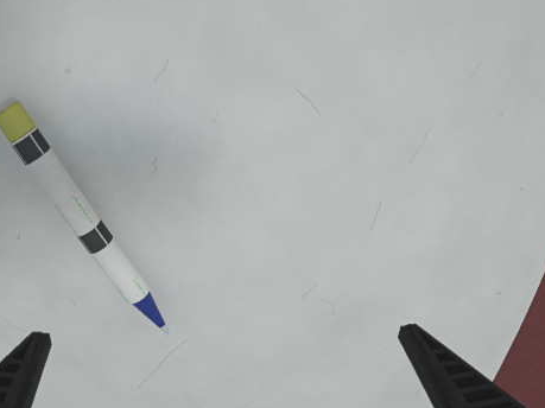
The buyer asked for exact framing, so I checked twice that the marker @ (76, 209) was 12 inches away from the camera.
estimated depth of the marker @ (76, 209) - 12 inches
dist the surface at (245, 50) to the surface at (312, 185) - 4.1 inches
